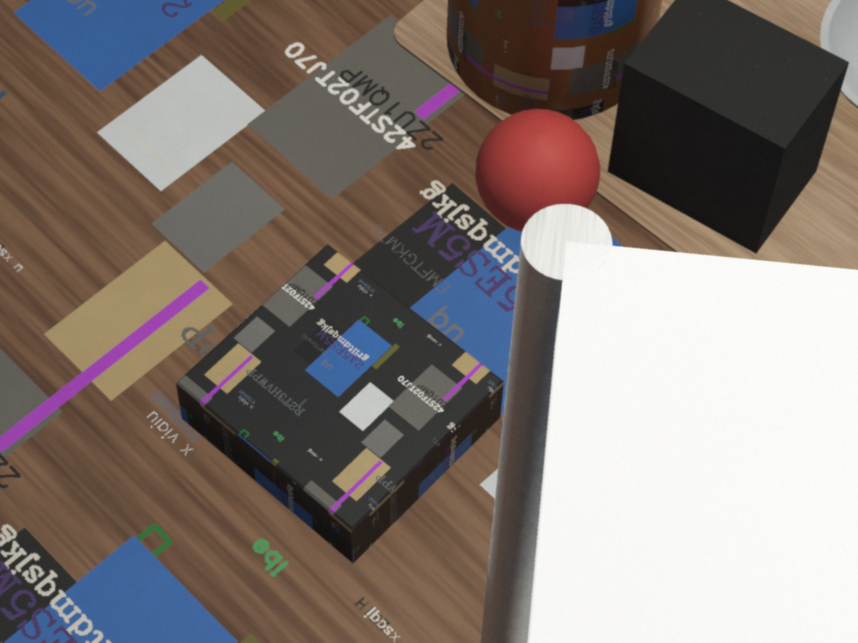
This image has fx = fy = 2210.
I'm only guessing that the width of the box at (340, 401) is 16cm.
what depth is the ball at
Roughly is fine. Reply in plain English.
77cm, roughly.

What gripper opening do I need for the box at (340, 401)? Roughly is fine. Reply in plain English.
Probably around 9cm.

